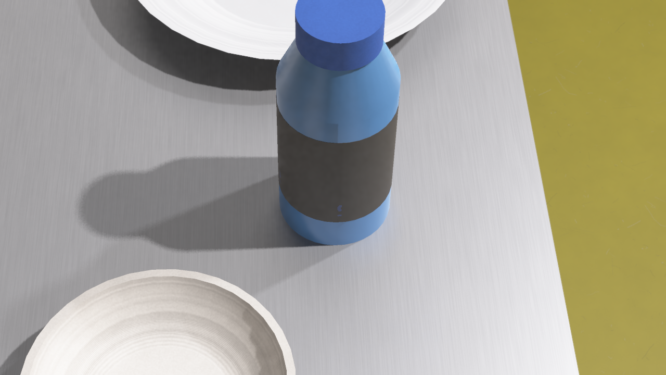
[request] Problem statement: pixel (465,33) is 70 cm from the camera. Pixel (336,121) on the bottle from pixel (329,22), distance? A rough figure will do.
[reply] About 4 cm
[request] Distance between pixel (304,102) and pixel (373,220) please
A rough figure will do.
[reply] About 9 cm
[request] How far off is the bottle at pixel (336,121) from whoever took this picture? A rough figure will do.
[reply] About 54 cm
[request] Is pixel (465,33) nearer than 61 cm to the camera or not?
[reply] No
